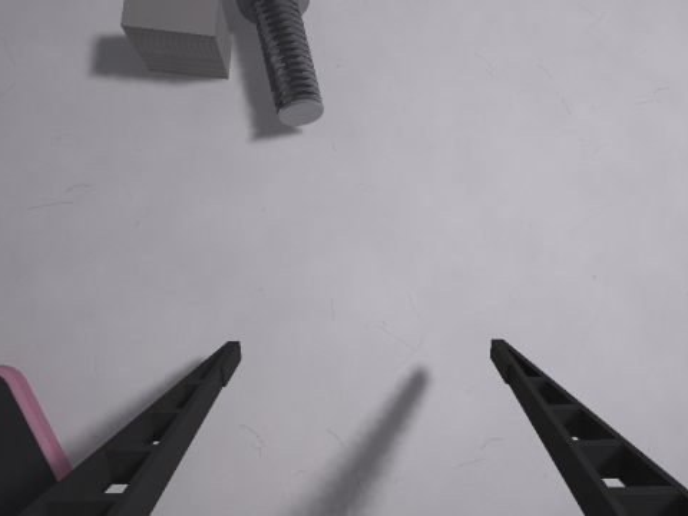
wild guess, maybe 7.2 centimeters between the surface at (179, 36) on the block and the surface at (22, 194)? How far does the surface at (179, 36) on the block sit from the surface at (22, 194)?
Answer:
8.8 centimeters
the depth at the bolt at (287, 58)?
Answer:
16.7 centimeters
